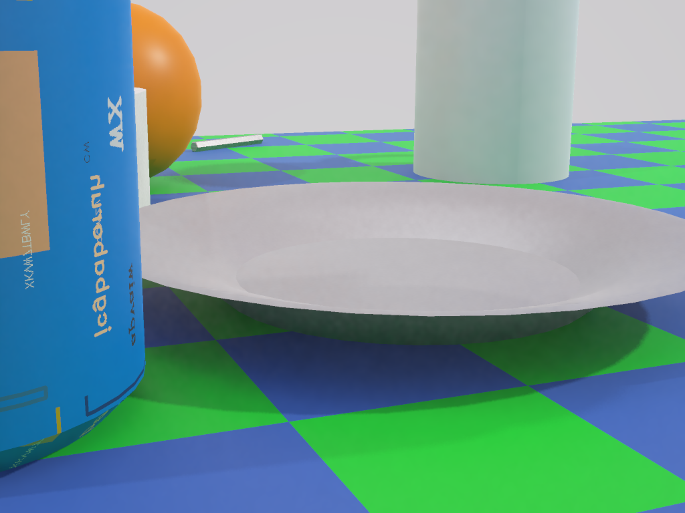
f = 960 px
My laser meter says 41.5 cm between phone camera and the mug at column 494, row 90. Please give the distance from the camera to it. 41.5 cm
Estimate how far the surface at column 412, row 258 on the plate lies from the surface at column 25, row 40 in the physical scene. 15.3 cm
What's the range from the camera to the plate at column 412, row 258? 26.7 cm
